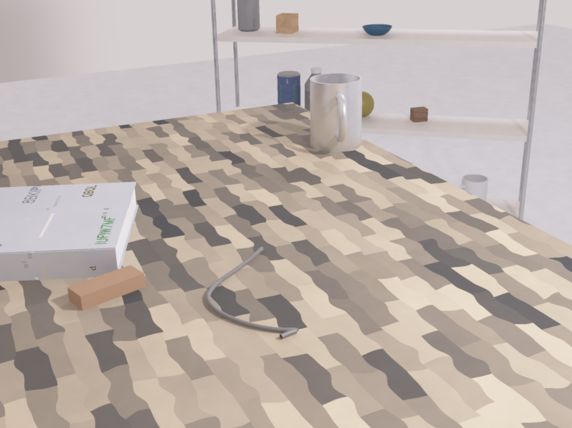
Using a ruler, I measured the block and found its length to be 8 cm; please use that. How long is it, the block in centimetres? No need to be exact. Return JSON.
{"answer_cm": 8}
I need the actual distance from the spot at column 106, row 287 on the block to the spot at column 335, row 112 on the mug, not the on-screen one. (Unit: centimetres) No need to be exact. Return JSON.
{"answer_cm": 55}
